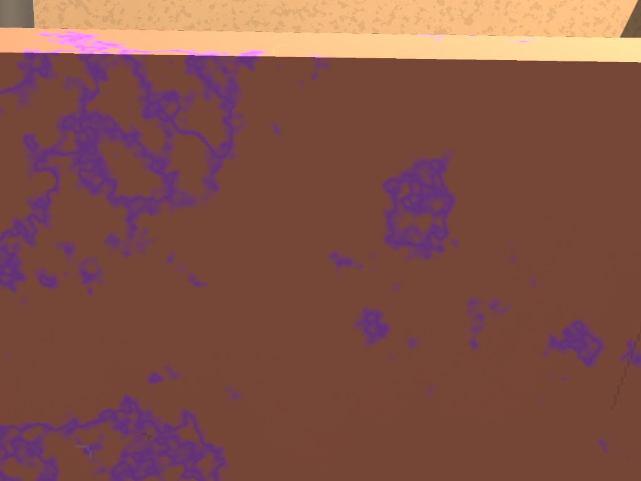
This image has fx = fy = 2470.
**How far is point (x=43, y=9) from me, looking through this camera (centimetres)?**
132.8 cm.

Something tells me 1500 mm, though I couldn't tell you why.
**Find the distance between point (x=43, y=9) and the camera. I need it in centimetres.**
132.8 cm.

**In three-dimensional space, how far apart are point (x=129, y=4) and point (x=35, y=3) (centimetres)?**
5 cm.

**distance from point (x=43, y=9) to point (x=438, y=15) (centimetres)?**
21.2 cm.

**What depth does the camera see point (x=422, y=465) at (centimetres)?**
44 cm.

